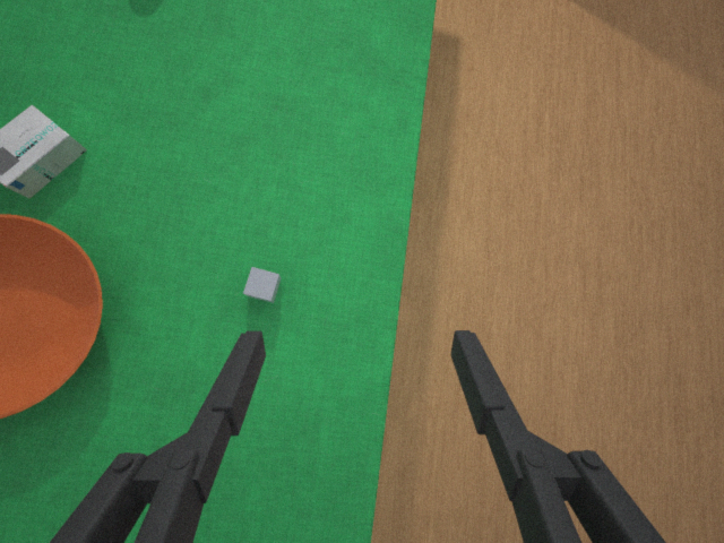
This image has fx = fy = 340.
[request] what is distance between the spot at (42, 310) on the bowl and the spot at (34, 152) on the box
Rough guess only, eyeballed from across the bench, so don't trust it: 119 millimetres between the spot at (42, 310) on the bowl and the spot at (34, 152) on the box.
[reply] Approximately 156 millimetres
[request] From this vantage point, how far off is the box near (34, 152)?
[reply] Approximately 337 millimetres
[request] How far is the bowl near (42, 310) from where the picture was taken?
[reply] Approximately 338 millimetres
